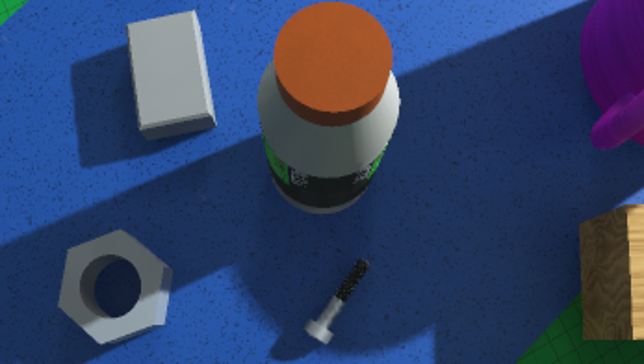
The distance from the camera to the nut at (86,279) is 27 cm.
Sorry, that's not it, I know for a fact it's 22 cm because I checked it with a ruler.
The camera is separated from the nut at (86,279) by 22 cm.
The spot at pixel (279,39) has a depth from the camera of 15 cm.
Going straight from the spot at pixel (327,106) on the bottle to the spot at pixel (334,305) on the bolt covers 10 cm.
